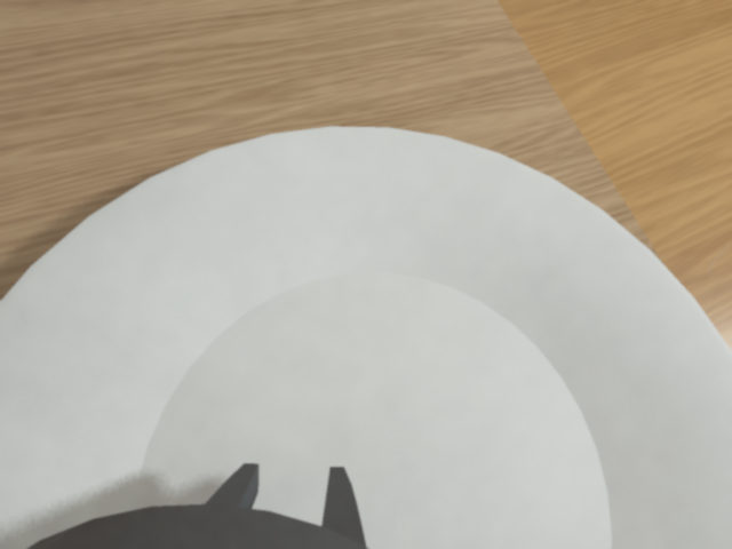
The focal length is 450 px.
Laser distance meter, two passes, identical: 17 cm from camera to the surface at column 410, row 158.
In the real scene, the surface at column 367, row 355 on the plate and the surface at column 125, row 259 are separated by 8.5 cm, point to point.
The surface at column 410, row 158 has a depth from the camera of 17 cm.
